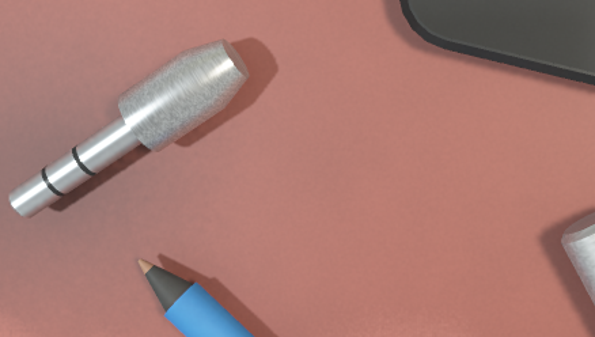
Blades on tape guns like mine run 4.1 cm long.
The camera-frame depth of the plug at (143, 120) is 16.2 cm.
